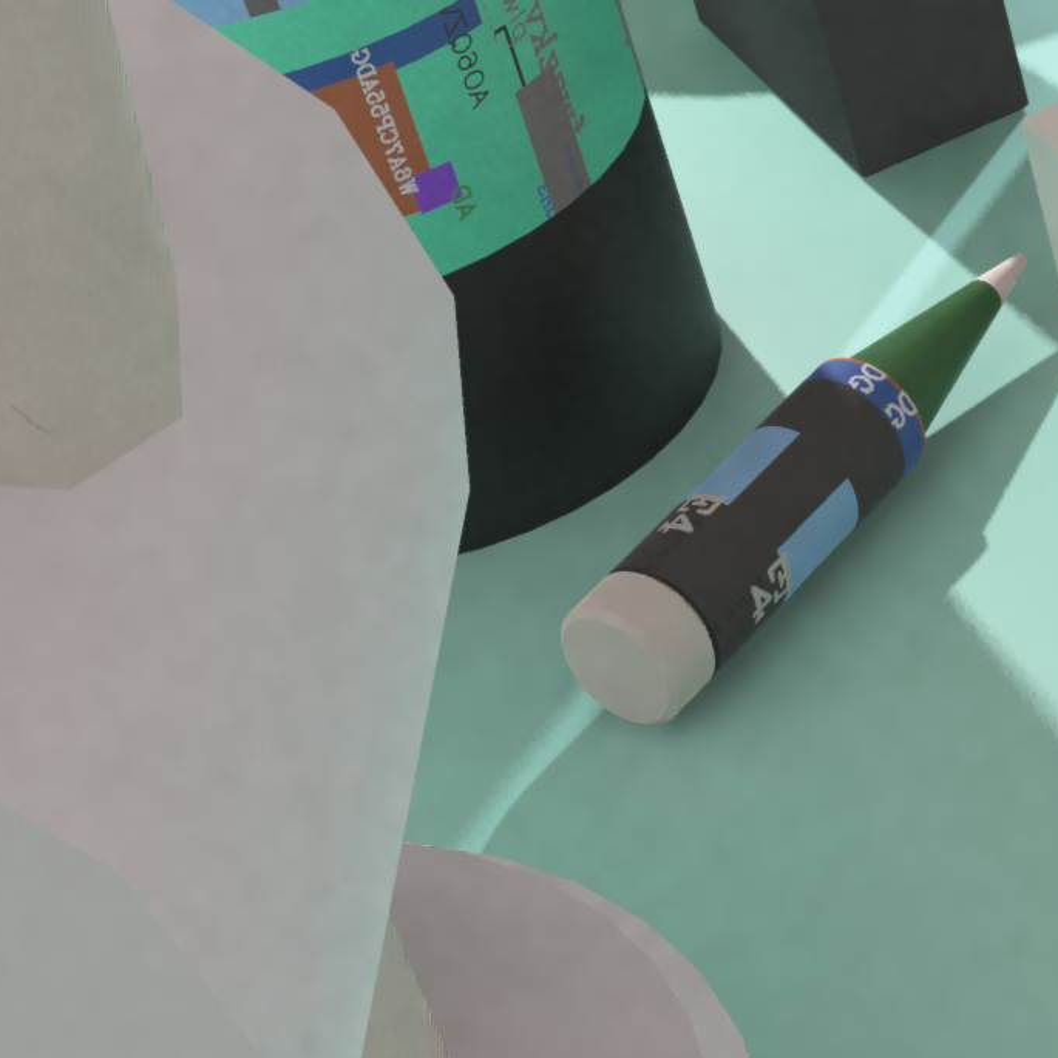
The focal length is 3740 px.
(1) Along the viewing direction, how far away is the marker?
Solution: I'd estimate 45.3 centimetres.
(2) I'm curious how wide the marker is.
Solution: Something like 1.7 centimetres.
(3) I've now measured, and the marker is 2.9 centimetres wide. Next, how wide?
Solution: 2.9 centimetres
